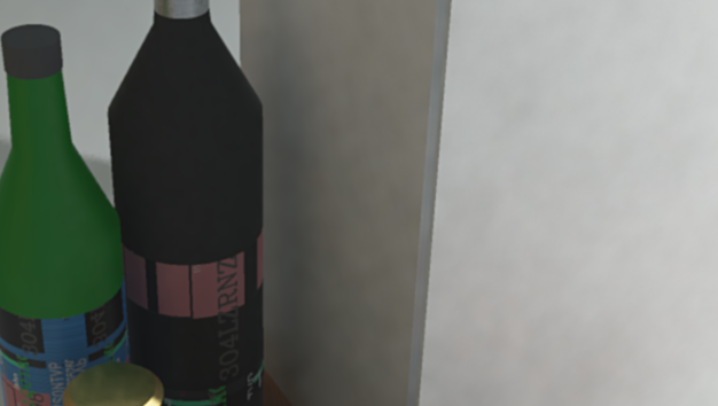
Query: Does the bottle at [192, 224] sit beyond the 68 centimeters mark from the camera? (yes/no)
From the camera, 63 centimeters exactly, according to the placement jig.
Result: no
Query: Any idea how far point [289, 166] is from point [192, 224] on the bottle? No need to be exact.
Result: 7 centimeters
